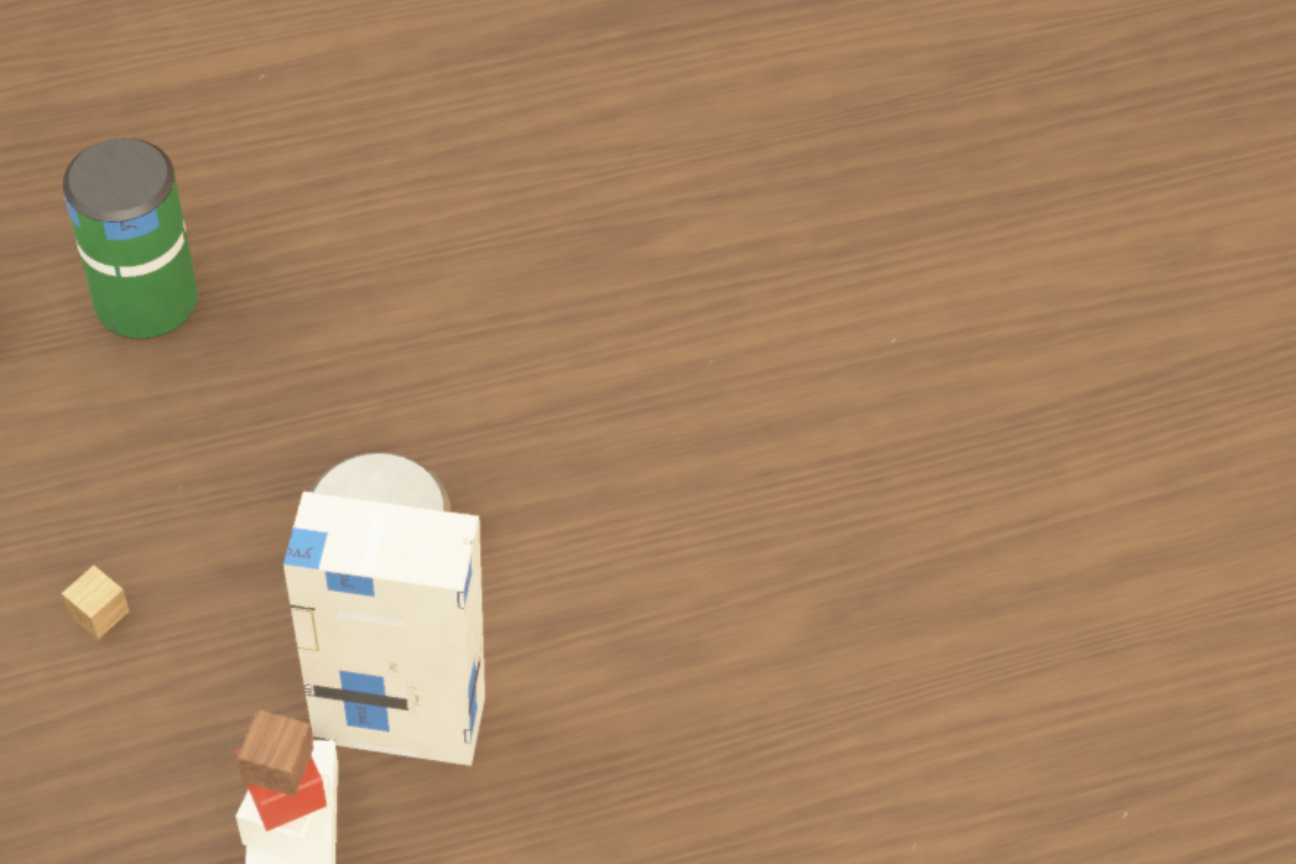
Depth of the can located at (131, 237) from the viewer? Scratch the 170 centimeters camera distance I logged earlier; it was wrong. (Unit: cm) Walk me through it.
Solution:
Actual span ≈ 13.0 cm
Edges: (108, 139), (157, 335)
Apparent span = √((157 − 108)² + (335 − 139)²) = 202 px
Focal length ≈ 2160 px
Depth = focal length × actual span ÷ apparent span = 2160 × 13.0 ÷ 202 = 139.0 cm
